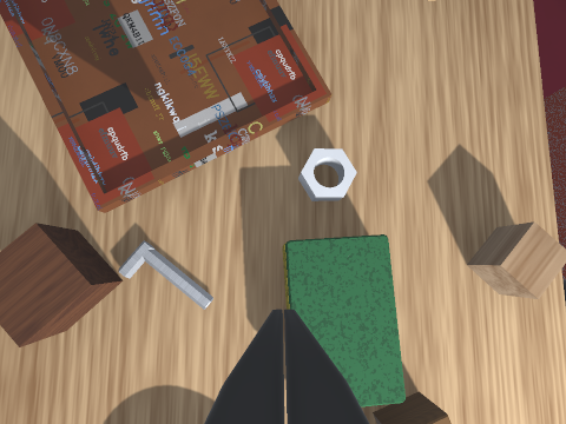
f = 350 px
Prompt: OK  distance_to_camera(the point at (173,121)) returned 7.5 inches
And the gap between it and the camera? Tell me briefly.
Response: The camera is 7.5 inches from the point at (173,121).

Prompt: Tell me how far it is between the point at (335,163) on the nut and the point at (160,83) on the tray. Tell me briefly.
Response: 4.1 inches

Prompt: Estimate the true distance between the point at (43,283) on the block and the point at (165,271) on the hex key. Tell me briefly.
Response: It comes to 2 inches.

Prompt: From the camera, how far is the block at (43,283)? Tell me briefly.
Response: That's 5.6 inches.

